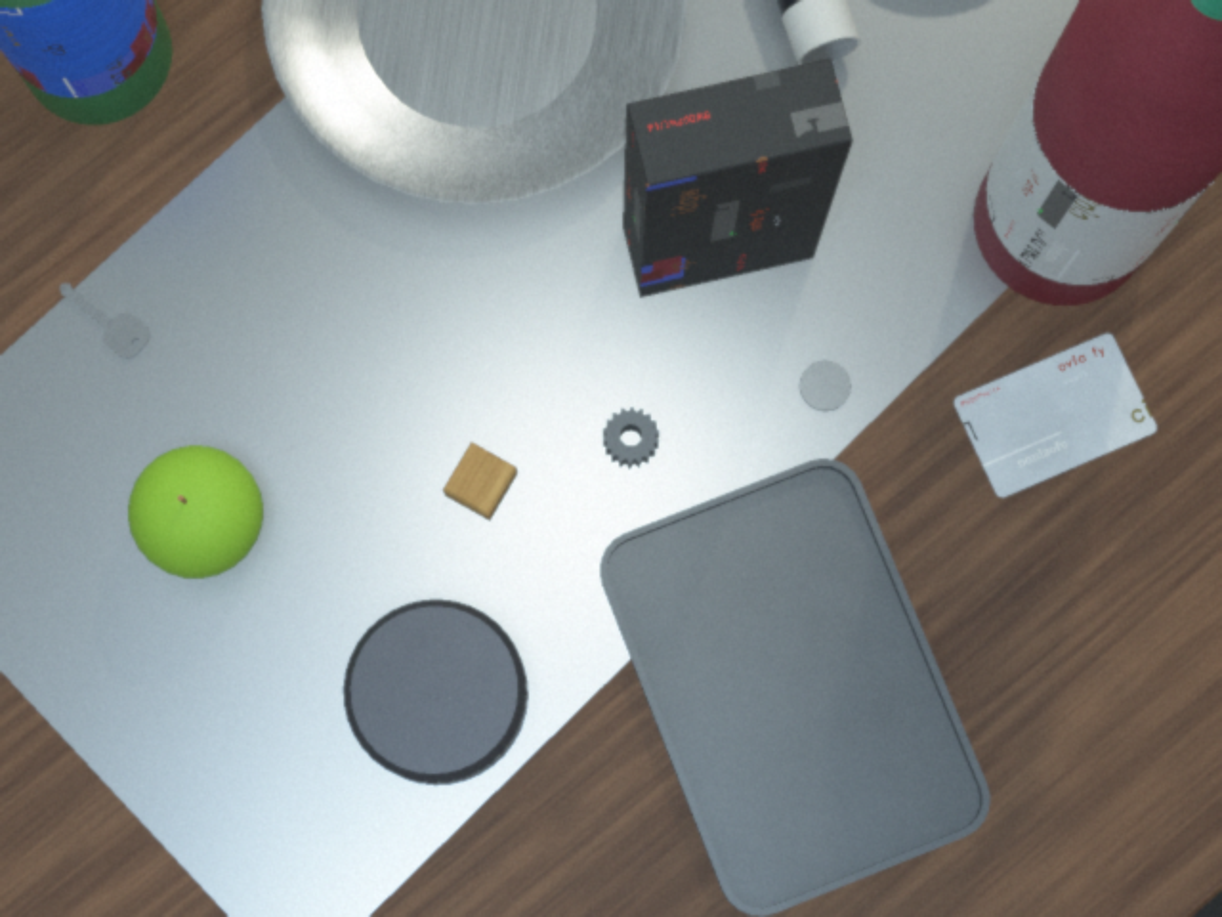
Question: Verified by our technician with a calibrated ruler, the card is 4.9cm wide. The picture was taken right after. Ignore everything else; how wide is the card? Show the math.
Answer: Physical span = 4.9 cm (as stated)
There's nothing to calculate: the width is 4.9 cm.
